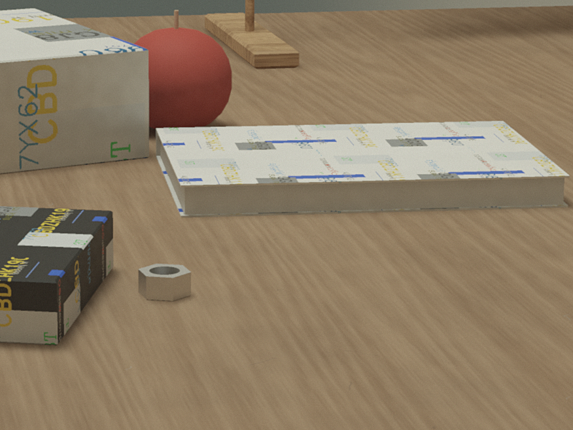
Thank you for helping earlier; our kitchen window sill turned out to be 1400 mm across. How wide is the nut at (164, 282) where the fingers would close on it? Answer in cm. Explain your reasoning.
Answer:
Depth: about 85.2 cm
Edges: (138, 282), (190, 282)
Span in pixels = 190 - 138 = 52 px
Focal length: about 2080 px
True span = depth * span in pixels / focal length = 85.2 * 52 / 2080 = 2.1 cm
